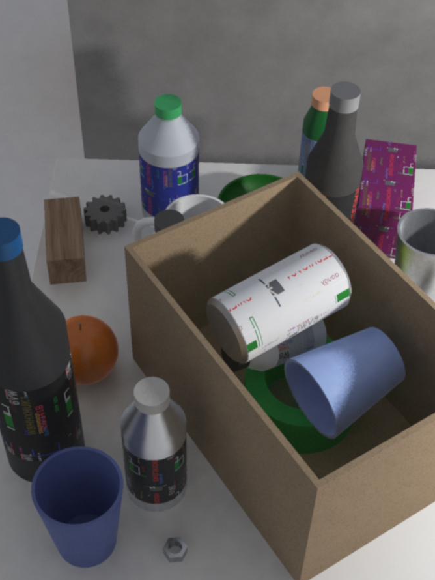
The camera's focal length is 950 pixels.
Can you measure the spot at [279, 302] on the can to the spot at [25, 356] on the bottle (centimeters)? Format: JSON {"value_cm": 22.6}
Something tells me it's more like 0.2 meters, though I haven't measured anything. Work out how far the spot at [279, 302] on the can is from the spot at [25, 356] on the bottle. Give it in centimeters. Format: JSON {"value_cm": 22.6}
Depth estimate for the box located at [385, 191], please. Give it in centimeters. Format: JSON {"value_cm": 108}
